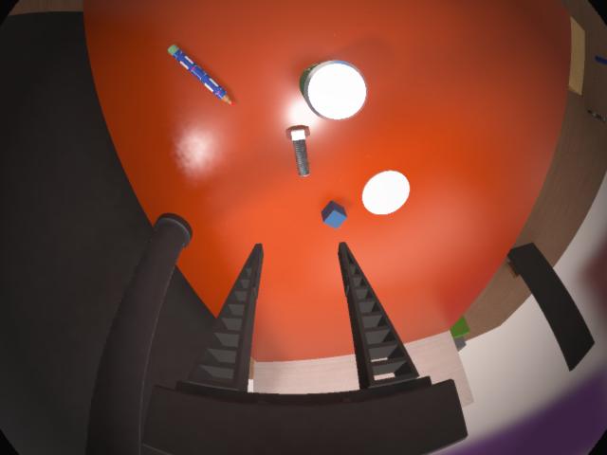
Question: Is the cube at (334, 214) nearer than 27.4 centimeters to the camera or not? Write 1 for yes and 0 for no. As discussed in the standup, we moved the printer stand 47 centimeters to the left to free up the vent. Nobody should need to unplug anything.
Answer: 0

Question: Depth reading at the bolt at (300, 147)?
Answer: around 32.9 centimeters

